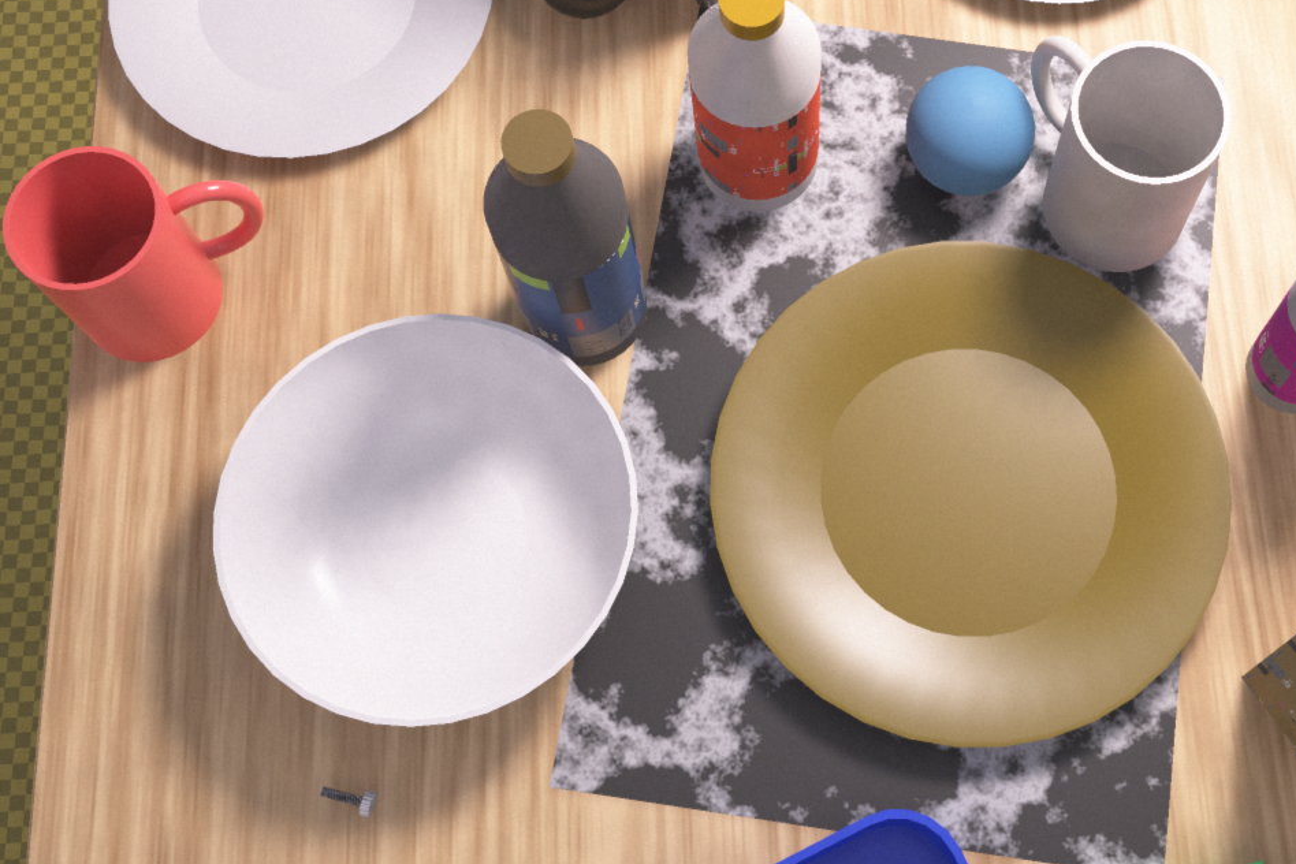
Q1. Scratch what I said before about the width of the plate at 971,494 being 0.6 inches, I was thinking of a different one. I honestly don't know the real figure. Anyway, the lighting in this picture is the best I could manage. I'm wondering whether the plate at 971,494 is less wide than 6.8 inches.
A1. nope

